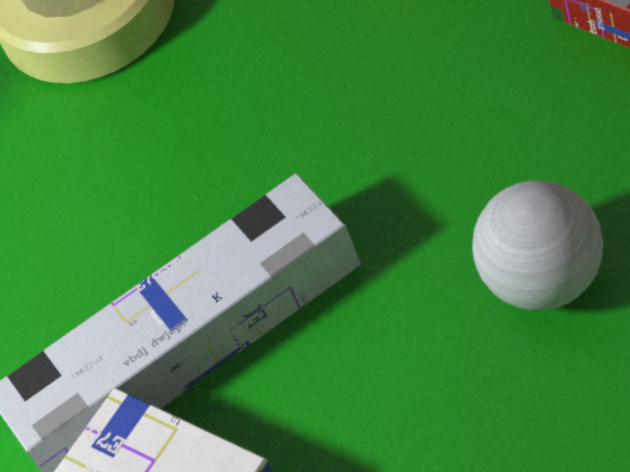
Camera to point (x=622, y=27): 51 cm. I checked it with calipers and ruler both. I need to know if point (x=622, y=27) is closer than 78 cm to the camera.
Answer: yes
